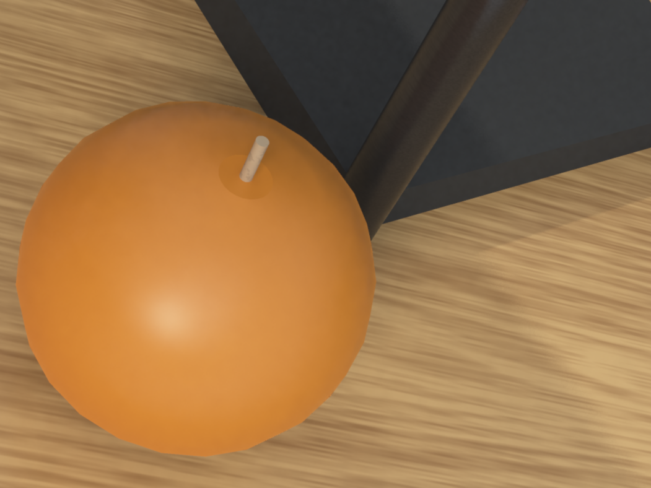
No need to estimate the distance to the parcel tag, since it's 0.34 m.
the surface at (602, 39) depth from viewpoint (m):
0.36
